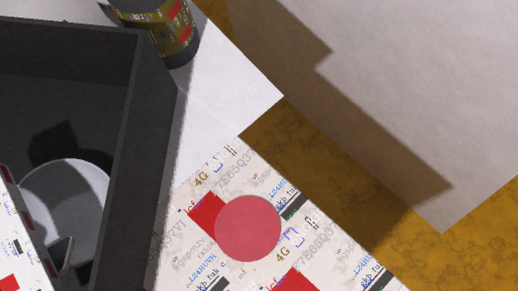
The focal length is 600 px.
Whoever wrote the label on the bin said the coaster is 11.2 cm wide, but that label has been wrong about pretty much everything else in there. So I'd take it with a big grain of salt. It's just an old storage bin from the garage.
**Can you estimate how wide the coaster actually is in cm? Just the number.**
8.7

